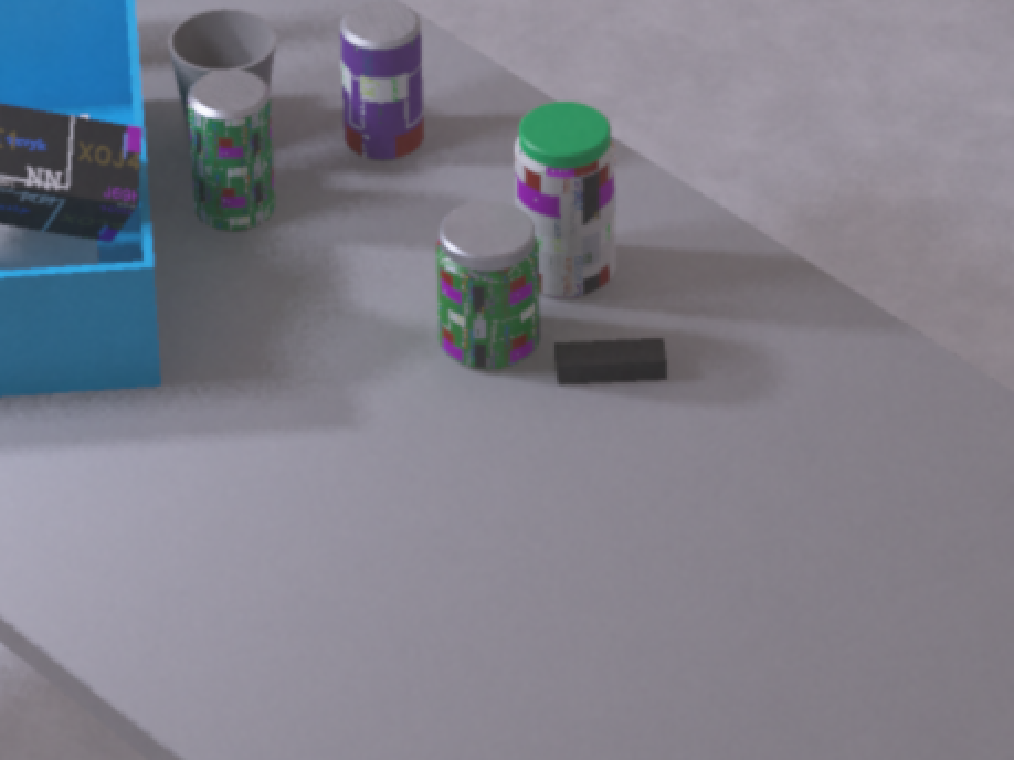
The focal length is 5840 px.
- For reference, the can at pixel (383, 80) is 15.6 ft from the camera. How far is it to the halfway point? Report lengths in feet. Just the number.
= 7.8
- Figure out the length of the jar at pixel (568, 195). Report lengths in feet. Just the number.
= 0.5
